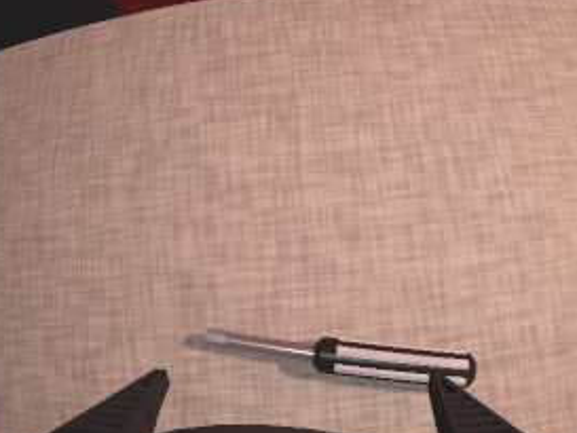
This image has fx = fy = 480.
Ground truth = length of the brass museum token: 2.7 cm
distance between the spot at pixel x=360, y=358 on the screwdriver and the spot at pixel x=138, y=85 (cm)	19.8
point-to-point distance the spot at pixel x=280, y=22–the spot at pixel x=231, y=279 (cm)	15.3
